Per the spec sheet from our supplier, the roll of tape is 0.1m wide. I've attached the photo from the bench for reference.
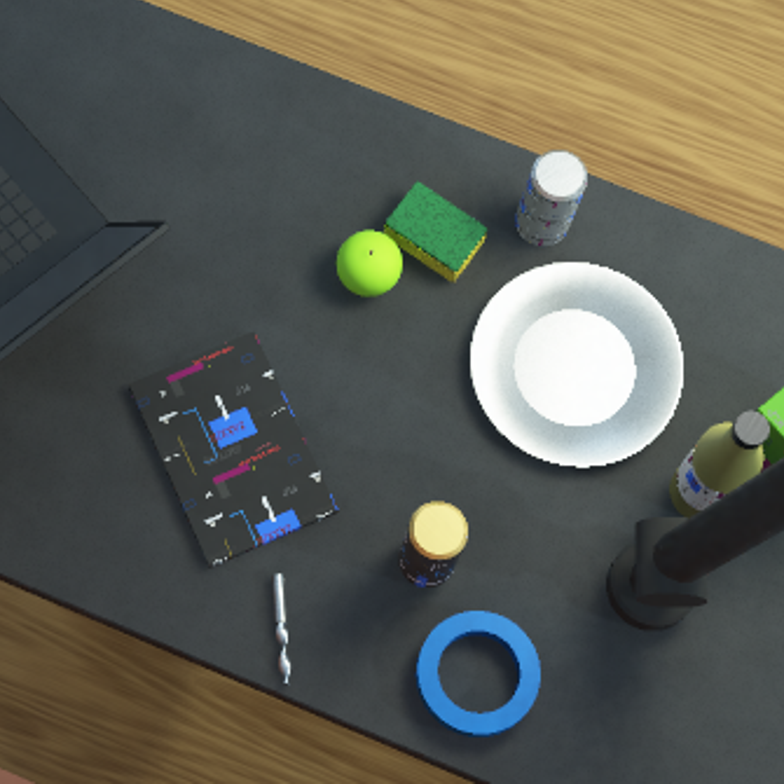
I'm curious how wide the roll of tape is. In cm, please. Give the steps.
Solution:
Actual size = 10.0 cm (your figure)
Answer: 10.0 cm
